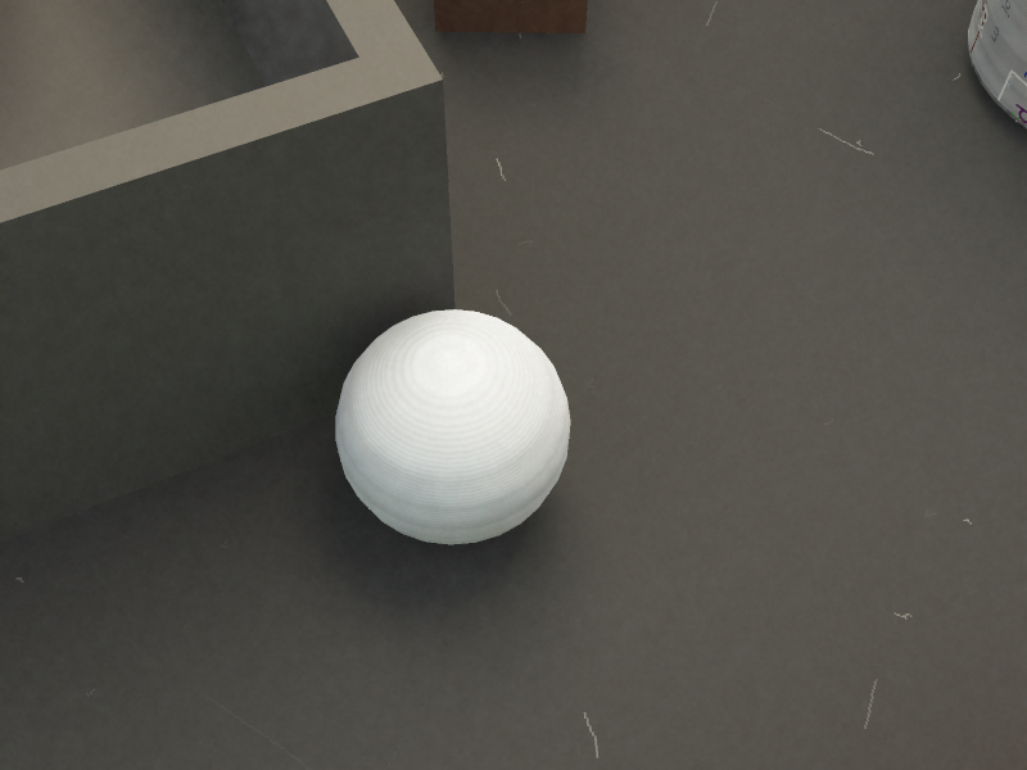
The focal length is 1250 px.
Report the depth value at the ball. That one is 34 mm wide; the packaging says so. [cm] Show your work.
Actual size ≈ 3.4 cm (as stated)
Endpoints: (365, 352), (541, 503)
Apparent size = √((541 − 365)² + (503 − 352)²) = 232 px
Depth = focal length × actual size ÷ apparent size = 1250 × 3.4 ÷ 232 = 18.3 cm
